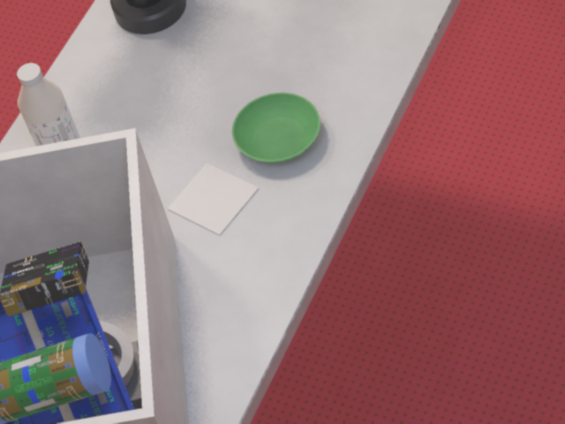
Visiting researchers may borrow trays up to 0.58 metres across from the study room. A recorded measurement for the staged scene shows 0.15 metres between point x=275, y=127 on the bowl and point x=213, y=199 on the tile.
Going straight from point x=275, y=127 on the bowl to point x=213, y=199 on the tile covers 0.15 metres.
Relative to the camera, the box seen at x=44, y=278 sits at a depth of 1.93 metres.
